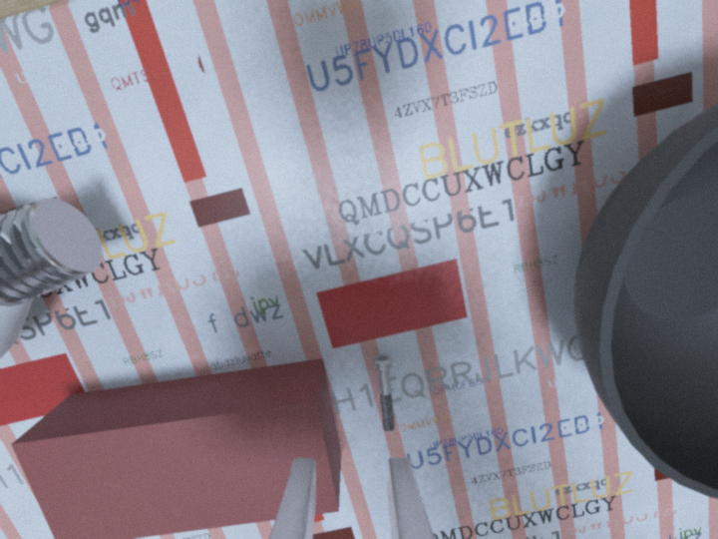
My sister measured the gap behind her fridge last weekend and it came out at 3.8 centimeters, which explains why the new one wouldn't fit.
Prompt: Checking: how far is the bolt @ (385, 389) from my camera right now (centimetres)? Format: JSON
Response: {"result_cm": 16.4}

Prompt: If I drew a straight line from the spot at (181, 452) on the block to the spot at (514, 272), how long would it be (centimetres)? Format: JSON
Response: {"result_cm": 14}

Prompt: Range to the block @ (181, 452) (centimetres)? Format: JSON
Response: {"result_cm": 14.3}

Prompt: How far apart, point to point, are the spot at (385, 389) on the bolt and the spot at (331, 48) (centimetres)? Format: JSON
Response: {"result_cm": 12.8}

